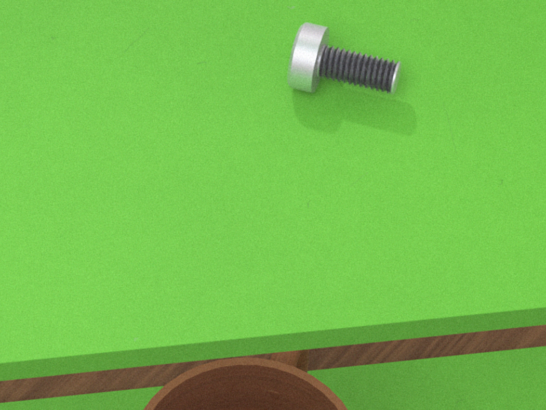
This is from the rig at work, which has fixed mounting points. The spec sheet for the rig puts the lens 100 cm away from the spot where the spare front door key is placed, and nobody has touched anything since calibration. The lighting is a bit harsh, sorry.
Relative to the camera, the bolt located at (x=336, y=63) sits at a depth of 61.4 cm.
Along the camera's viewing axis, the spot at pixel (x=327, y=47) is 61.6 cm out.
